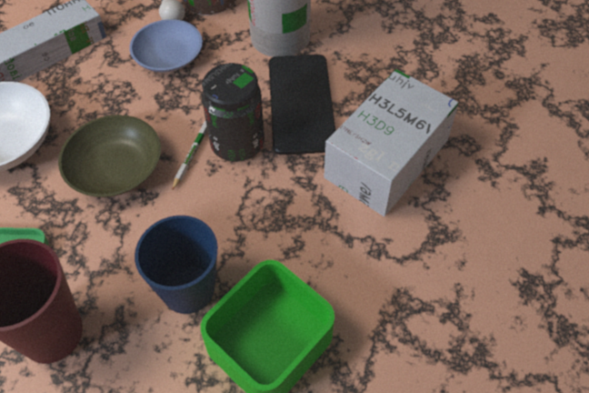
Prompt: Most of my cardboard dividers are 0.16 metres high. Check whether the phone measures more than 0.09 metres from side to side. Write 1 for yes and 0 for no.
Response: 0

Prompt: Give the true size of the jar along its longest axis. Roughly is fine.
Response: Approximately 0.11 metres.

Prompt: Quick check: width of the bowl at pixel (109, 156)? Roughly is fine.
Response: Looks like 0.11 metres.

